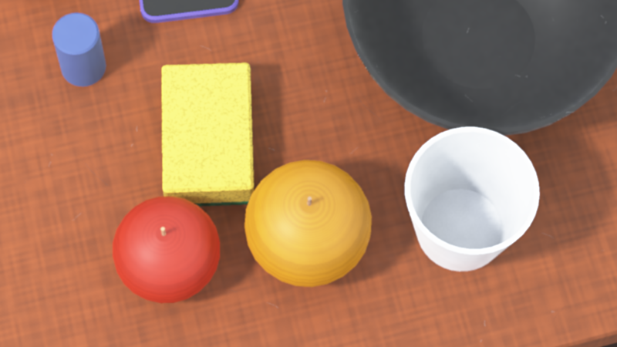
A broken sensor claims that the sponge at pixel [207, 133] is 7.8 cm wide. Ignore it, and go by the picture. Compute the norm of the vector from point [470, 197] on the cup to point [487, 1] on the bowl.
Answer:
The straight-line distance between point [470, 197] on the cup and point [487, 1] on the bowl is 14.9 cm.
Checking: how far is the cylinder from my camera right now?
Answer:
The distance from the camera to the cylinder is 118.9 cm.
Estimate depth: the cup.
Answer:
The camera sees the cup at a depth of 122.3 cm.
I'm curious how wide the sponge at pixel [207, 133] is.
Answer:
The sponge at pixel [207, 133] measures 5.9 cm across.
